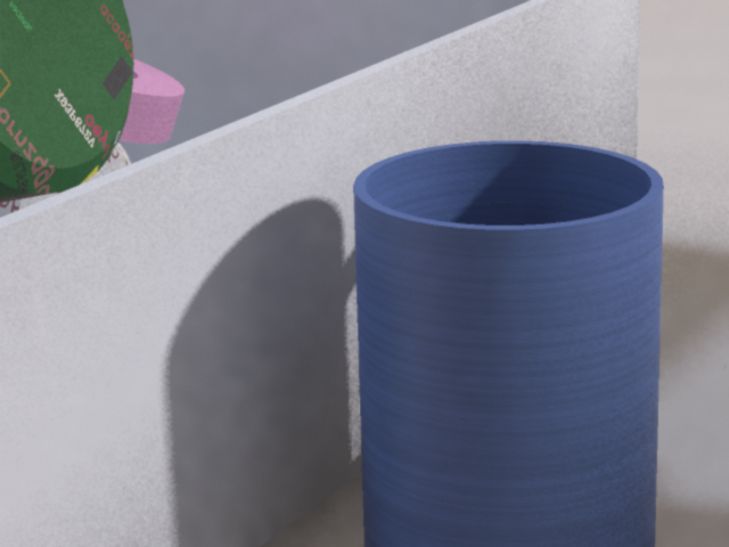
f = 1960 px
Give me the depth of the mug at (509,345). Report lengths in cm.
47.3 centimeters
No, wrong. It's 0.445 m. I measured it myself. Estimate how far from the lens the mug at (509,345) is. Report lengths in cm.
44.5 centimeters
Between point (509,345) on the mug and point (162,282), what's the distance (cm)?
8.2 centimeters
